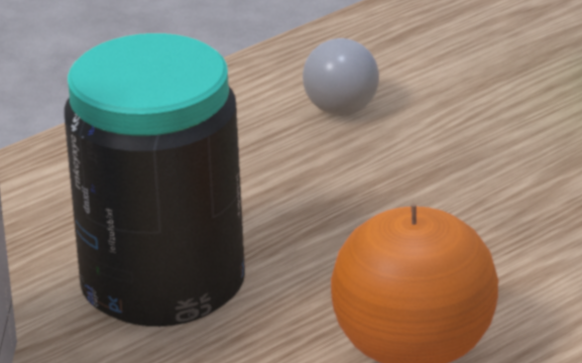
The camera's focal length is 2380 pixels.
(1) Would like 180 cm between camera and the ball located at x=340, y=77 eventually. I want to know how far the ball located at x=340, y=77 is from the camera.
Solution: 130 cm
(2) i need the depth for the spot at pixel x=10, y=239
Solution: 123.2 cm
